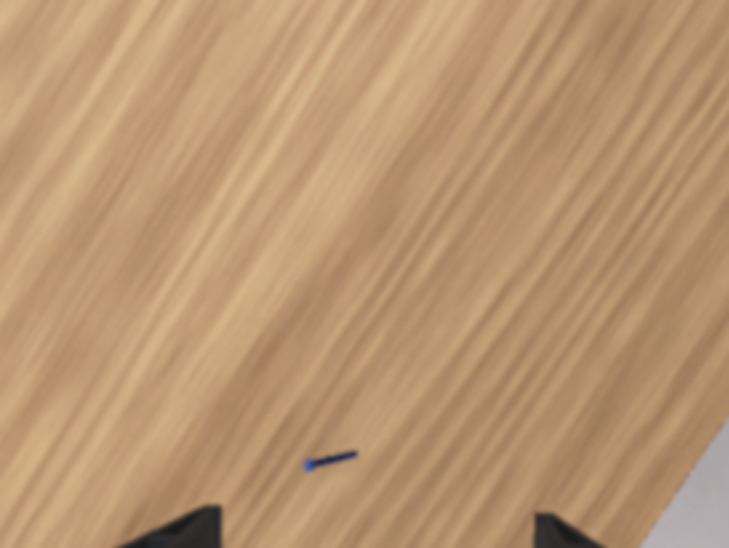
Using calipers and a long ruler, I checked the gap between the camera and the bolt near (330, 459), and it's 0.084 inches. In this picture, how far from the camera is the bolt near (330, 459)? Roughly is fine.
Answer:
That 0.084 inches doesn't fit this picture. I'd estimate 11 inches.
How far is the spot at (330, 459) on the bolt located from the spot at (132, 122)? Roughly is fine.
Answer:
7 inches
